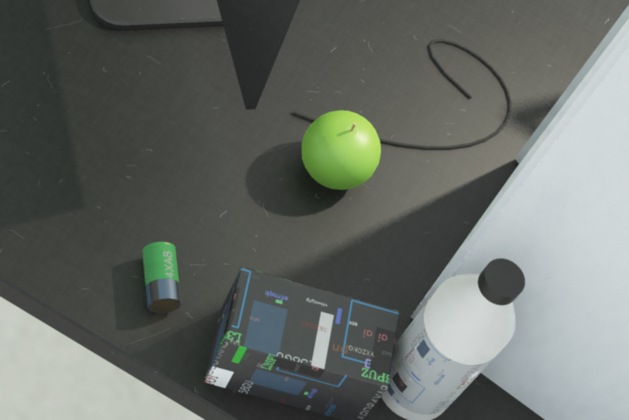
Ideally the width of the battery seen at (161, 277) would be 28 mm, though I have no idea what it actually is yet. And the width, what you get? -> Around 25 mm.
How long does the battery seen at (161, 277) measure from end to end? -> Around 55 mm.
